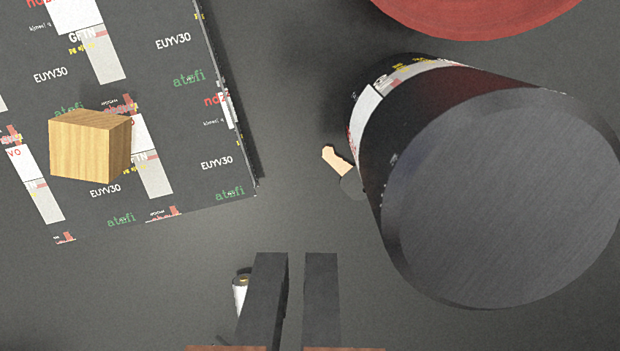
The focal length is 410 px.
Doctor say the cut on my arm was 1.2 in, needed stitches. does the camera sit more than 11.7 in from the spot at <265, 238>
no
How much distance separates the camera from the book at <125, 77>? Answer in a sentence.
In camera coordinates, the book at <125, 77> has a depth of 7.8 in.
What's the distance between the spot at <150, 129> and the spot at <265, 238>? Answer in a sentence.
The distance from the spot at <150, 129> to the spot at <265, 238> is 3.6 in.
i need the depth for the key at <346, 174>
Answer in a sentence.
The depth of the key at <346, 174> is 9 in.
